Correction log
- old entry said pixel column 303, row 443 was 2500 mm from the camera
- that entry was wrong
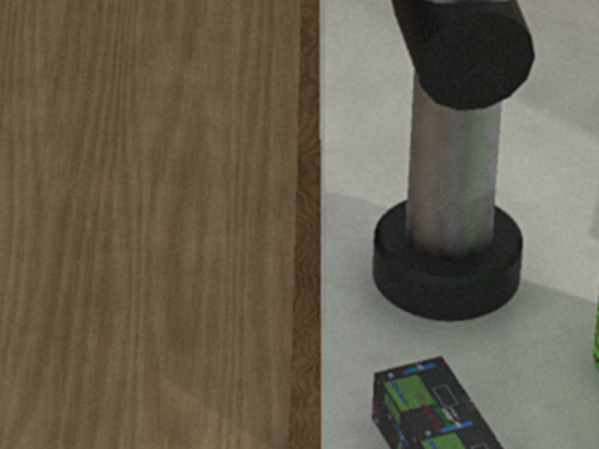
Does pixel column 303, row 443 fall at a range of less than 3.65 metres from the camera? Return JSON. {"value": true}
